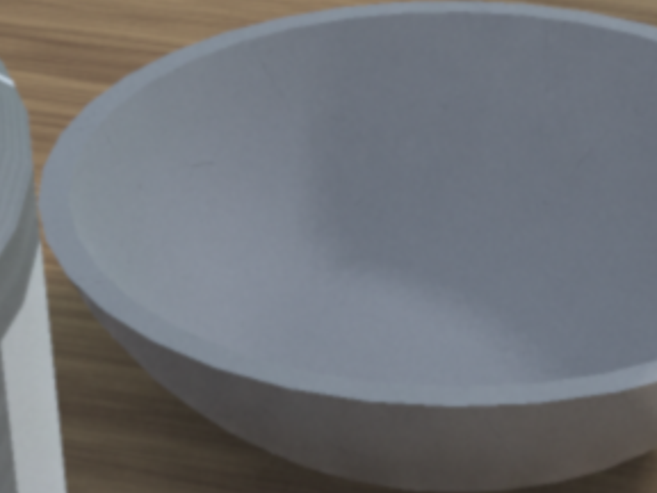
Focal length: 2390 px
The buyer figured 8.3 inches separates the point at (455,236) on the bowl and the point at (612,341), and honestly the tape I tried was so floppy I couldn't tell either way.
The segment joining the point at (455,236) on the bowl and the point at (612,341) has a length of 1.1 inches.
